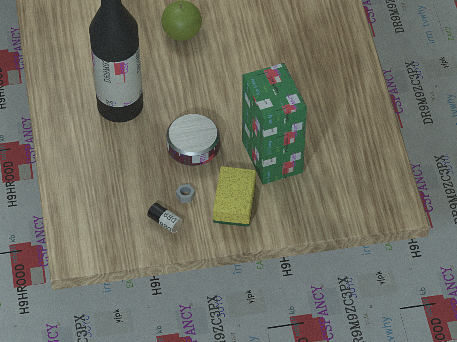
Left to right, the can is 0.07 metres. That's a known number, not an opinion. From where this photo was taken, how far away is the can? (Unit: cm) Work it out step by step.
Actual span ≈ 7.0 cm (given)
Opposite edges: (166, 139), (219, 139)
Span in pixels = 219 - 166 = 53 px
Focal length ≈ 1610 px
Depth = focal length × actual span / span in pixels = 1610 × 7.0 / 53 = 212.6 cm
